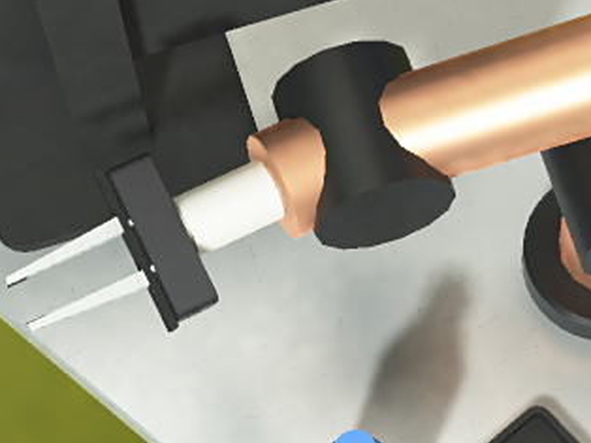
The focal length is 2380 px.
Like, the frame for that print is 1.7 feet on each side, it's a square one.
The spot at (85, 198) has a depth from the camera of 6.1 feet.
